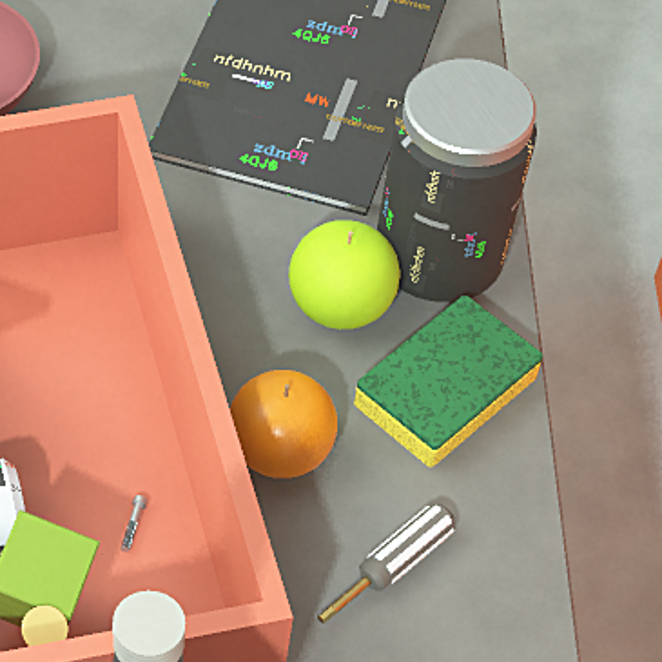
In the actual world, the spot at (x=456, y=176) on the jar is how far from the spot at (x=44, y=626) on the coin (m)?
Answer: About 0.374 m
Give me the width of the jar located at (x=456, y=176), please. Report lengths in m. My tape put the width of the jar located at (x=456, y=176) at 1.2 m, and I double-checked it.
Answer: About 0.082 m, going by the photo. Is 1.2 m a typo?
